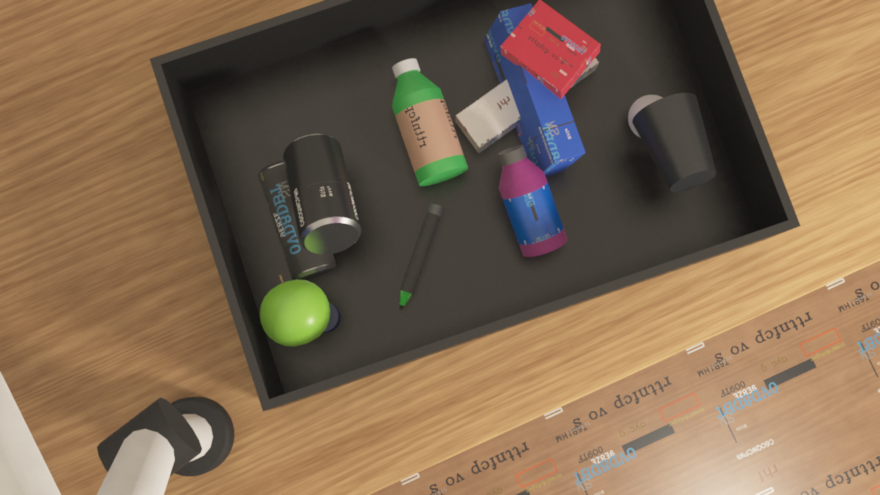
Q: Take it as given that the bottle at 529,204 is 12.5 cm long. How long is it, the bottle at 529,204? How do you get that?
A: Real size ≈ 12.5 cm (from the question)
Answer: 12.5 cm
